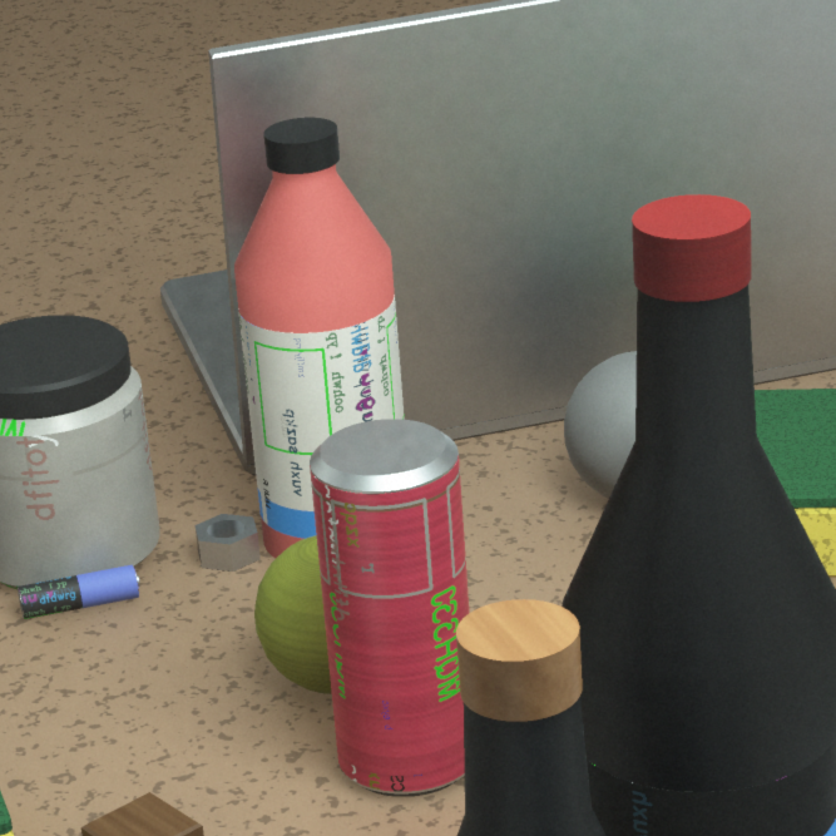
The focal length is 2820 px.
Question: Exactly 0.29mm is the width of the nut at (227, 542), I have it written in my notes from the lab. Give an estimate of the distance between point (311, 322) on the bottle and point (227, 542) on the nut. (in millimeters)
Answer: 112mm.

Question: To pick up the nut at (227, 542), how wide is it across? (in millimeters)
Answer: That 0.29mm doesn't fit this picture. I'd estimate 26mm.

